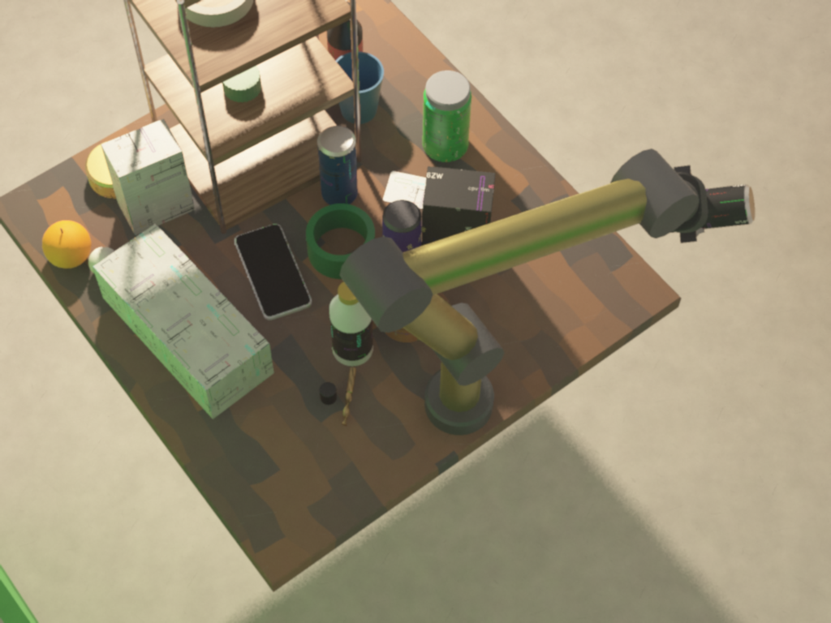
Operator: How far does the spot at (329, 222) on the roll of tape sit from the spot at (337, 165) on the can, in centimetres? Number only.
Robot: 10
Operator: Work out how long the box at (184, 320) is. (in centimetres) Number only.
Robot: 26
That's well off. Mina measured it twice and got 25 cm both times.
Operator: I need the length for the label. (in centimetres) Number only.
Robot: 25
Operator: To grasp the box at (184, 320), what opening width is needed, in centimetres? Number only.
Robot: 12
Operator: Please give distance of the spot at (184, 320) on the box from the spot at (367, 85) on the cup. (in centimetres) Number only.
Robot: 47
